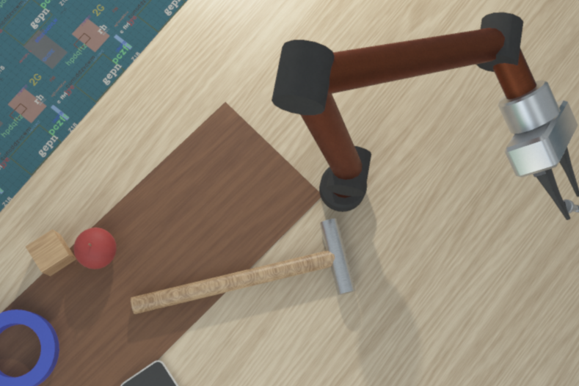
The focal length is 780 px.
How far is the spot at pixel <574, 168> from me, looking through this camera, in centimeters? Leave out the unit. 120.7
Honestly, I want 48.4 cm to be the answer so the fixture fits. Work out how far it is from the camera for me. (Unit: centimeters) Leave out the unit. 120.7
